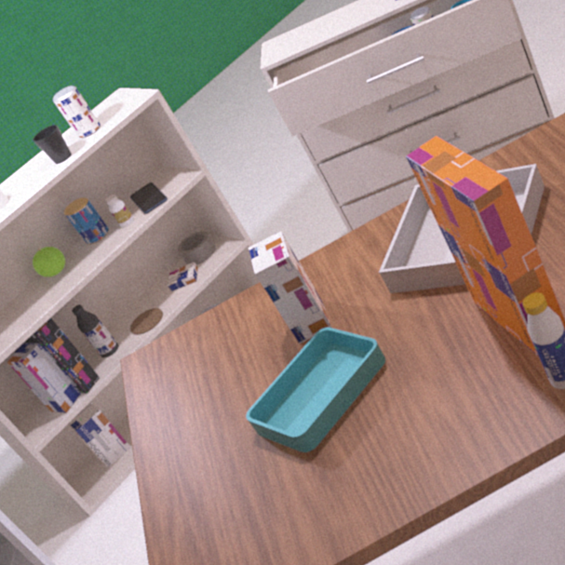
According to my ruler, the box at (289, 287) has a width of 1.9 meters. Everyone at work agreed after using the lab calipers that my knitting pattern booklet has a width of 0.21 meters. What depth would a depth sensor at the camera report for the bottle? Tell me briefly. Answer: Maybe 1.34 meters.
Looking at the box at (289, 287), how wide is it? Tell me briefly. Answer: I think there's been a mix-up: it looks like 0.07 meters, not 1.9 meters.
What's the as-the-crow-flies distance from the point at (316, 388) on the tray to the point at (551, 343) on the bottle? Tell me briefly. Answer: ~0.44 meters
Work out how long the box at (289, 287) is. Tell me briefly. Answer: It's 0.18 meters long.
